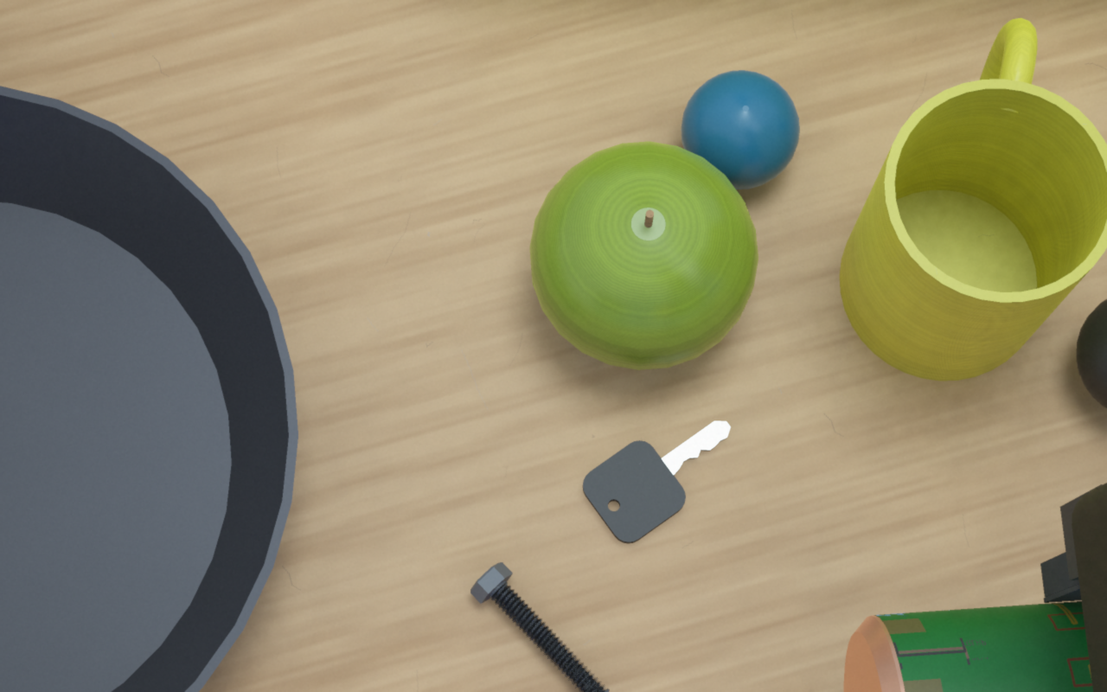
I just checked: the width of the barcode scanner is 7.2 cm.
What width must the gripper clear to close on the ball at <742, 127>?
about 3.8 cm

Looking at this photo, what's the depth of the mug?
about 69.9 cm

